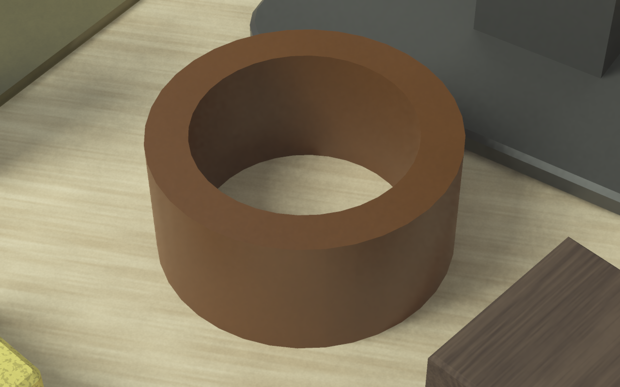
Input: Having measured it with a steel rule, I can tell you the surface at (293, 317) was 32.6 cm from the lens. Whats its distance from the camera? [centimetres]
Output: 32.6 cm
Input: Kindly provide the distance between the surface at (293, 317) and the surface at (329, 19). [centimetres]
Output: About 12 cm
